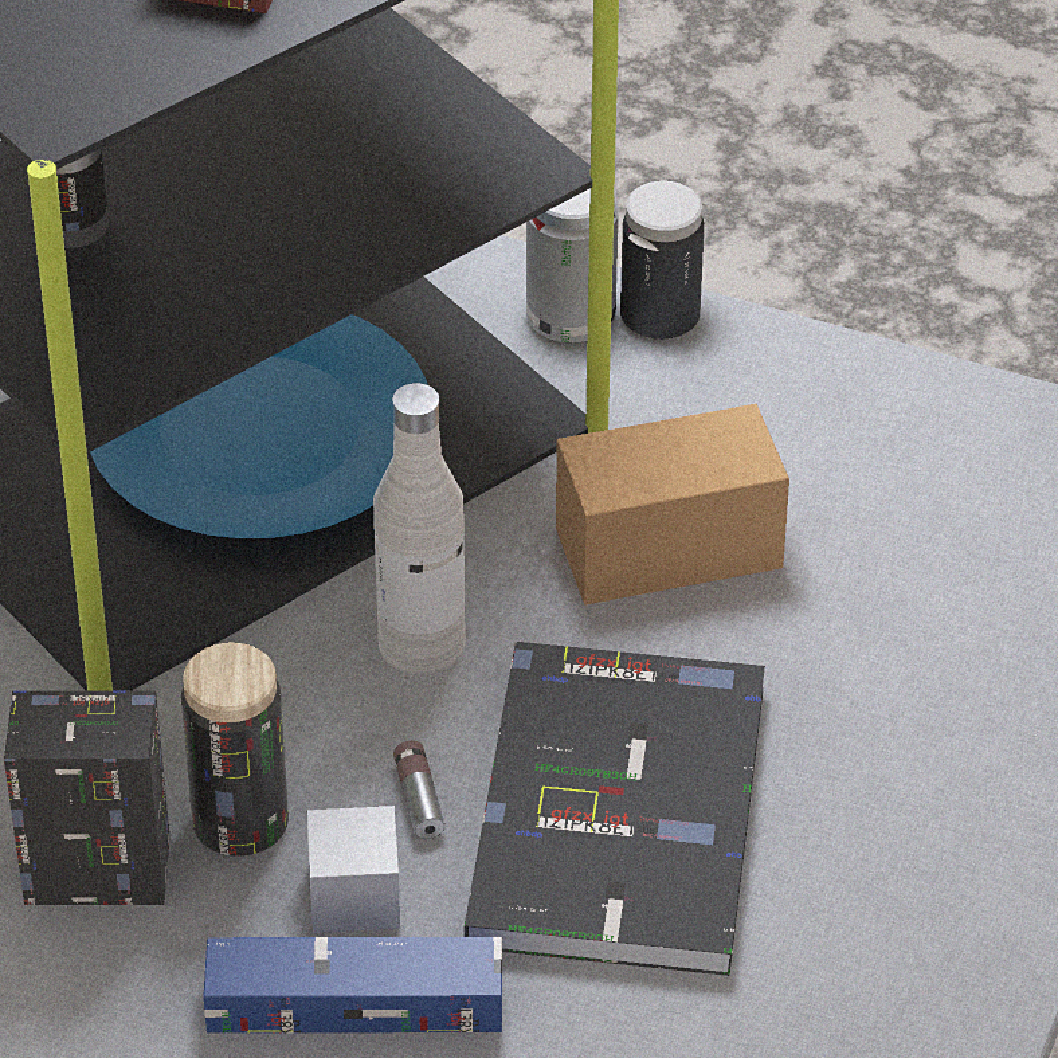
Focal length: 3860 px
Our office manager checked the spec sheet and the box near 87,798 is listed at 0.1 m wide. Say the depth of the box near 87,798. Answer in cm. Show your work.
Real size = 10.0 cm (as stated)
Opposite edges: (10, 798), (165, 798)
Size in pixels = 165 - 10 = 155 px
Depth = focal length * real size / size in pixels = 3860 * 10.0 / 155 = 249.0 cm
